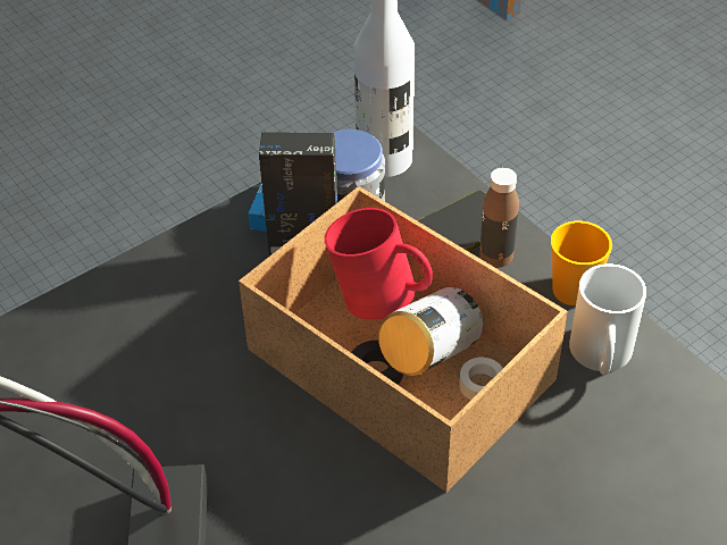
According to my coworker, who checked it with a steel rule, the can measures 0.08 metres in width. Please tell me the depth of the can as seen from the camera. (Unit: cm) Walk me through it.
True size ≈ 8.0 cm (from the question)
Opposite edges: (416, 300), (445, 359)
Size in pixels = √((445 - 416)² + (359 - 300)²) = 66 px
Focal length ≈ 1230 px
Depth = focal length · true size / size in pixels = 1230 · 8.0 / 66 = 149.1 cm
